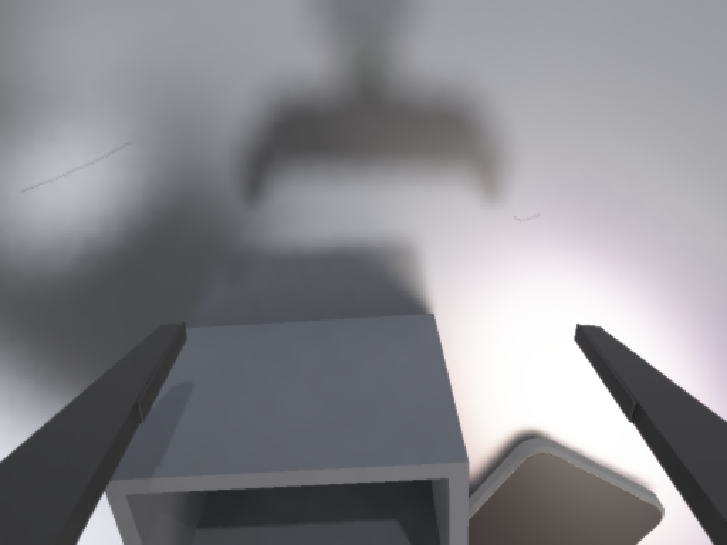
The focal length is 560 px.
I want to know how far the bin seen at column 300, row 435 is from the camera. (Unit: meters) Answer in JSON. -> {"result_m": 0.149}
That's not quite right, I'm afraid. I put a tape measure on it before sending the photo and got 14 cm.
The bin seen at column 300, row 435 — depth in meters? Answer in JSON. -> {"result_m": 0.14}
